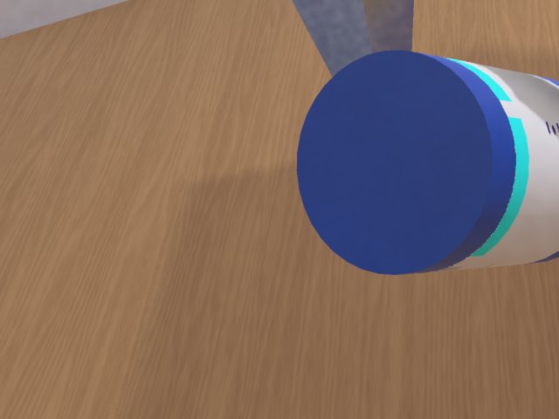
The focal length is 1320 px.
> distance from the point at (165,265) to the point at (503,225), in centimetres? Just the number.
213.8
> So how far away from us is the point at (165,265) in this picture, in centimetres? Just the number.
249.3
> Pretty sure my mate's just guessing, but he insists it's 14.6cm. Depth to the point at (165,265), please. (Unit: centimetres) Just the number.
249.3
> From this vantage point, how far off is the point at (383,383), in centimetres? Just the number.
202.7
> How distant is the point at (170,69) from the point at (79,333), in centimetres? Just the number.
104.9
